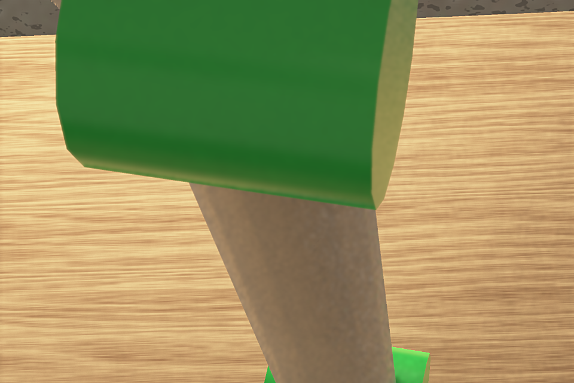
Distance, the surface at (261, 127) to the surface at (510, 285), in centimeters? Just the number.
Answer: 55.9
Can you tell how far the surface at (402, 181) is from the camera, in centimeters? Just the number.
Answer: 84.3
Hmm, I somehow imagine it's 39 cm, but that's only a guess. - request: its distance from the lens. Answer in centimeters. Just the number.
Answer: 84.3
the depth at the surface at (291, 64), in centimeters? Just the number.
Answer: 25.9
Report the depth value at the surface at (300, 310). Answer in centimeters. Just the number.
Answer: 38.6
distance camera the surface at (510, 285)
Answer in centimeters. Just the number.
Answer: 80.3
